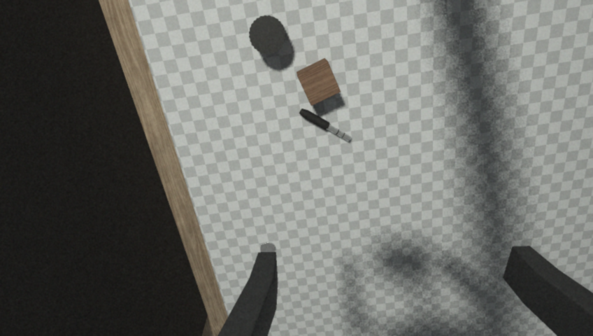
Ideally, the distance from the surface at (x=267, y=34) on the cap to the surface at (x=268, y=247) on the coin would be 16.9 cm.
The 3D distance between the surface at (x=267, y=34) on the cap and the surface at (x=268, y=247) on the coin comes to 25.7 cm.
